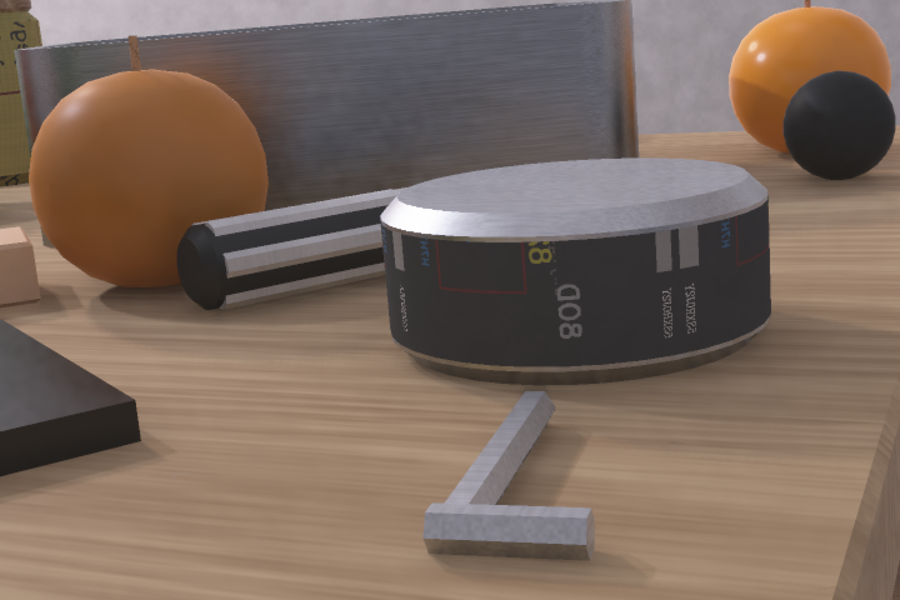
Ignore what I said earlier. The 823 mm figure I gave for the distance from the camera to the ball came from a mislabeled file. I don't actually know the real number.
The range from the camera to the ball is 466 mm.
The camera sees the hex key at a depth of 182 mm.
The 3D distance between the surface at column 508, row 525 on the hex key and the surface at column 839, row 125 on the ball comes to 326 mm.
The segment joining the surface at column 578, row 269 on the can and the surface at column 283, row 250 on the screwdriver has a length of 119 mm.
